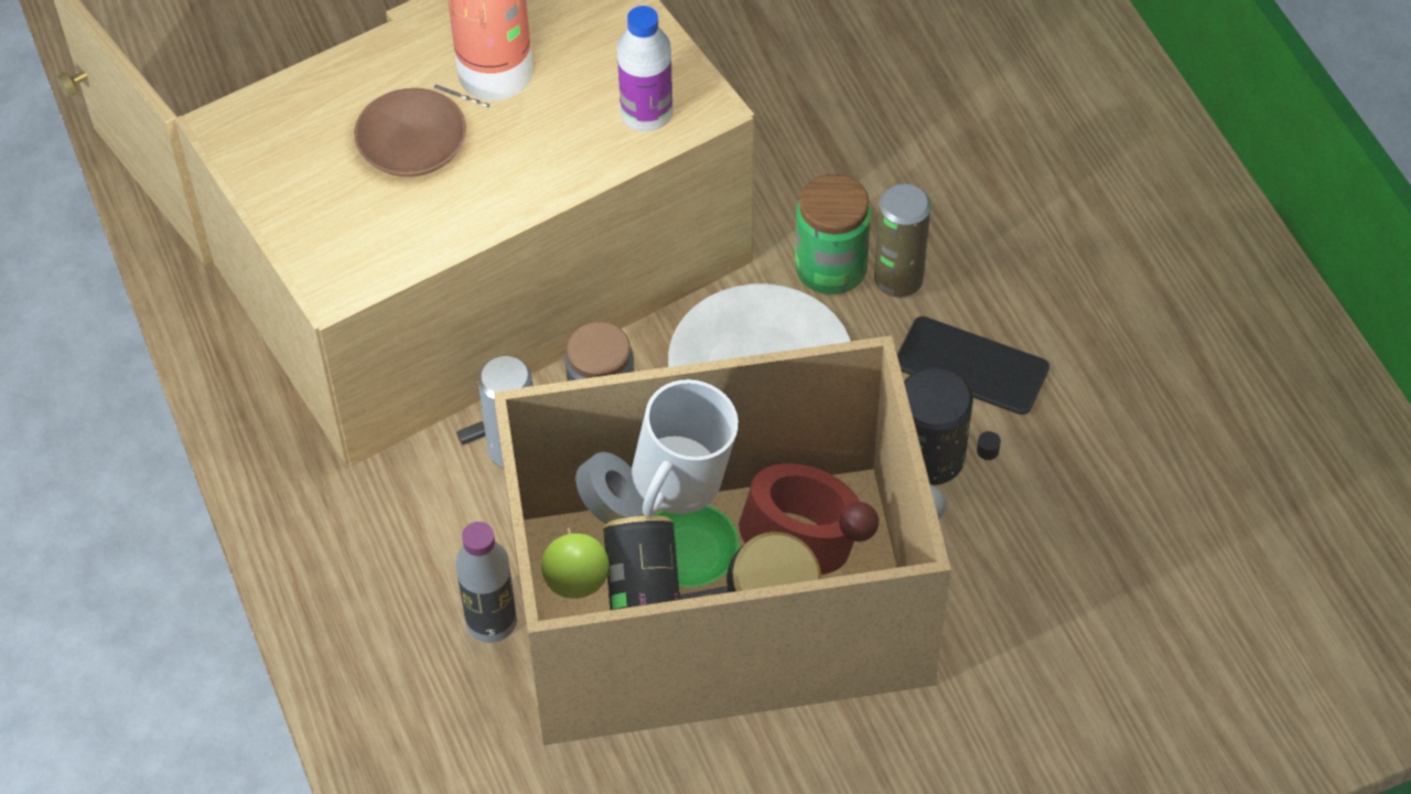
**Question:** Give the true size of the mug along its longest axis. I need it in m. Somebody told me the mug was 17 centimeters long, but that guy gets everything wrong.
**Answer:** 0.12m

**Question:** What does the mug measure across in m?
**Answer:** 0.08m

